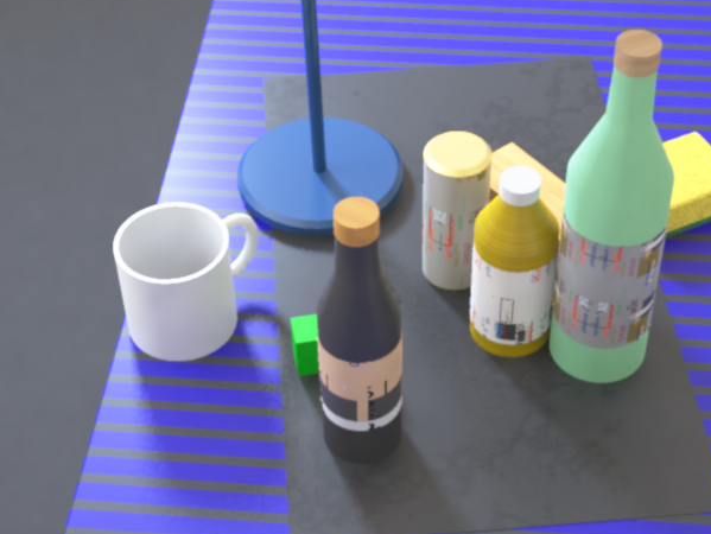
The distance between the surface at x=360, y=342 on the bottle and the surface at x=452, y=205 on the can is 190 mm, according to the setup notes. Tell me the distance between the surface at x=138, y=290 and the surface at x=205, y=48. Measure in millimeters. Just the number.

404

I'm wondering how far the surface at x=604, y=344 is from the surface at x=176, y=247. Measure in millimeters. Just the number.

350

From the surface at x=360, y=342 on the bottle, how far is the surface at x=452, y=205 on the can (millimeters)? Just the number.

190

